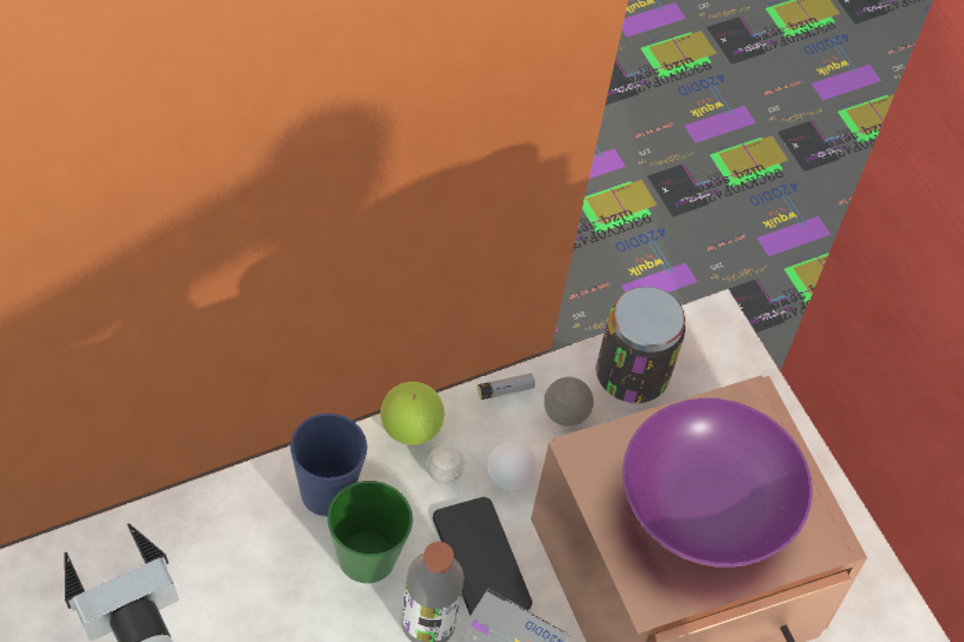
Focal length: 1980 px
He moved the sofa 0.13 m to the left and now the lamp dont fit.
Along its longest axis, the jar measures 0.14 m.
